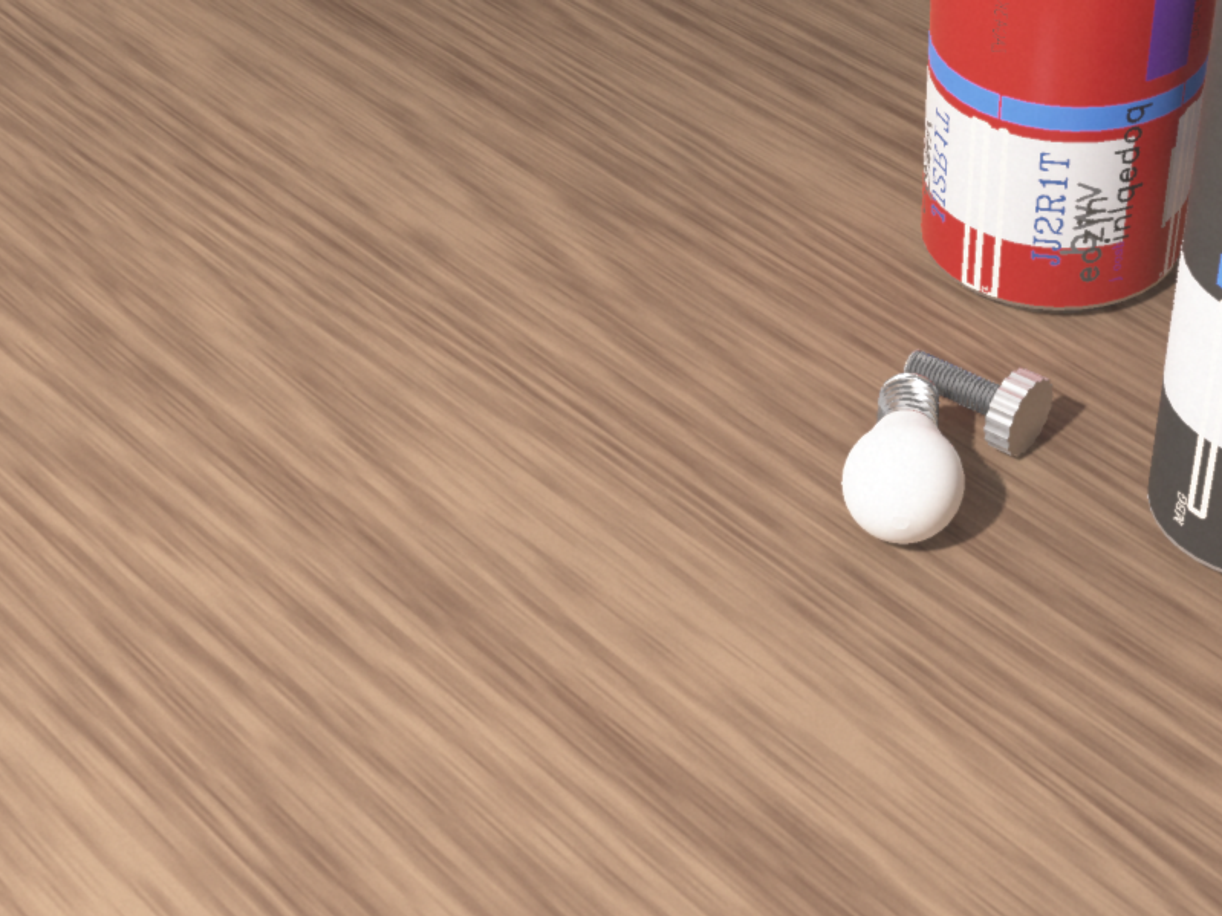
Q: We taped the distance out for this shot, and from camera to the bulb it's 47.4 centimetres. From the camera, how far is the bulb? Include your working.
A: Depth ≈ 47.4 cm, as given
So the depth is 47.4 cm.
